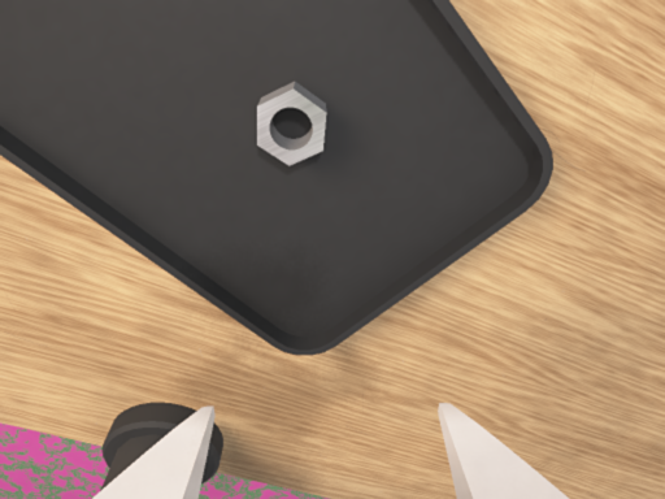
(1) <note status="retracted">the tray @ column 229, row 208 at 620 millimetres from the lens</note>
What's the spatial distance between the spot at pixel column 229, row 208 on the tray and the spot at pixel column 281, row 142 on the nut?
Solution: I get 54 millimetres.
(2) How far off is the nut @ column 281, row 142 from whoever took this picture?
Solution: About 222 millimetres.
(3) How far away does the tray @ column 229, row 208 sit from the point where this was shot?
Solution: About 253 millimetres from the camera.
